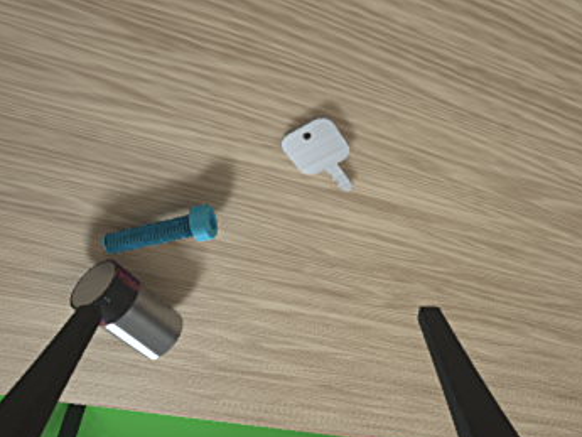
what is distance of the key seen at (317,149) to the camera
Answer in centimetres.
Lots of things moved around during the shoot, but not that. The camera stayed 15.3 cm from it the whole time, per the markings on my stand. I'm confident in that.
15.3cm
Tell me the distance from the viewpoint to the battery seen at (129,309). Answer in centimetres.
roughly 18.7cm
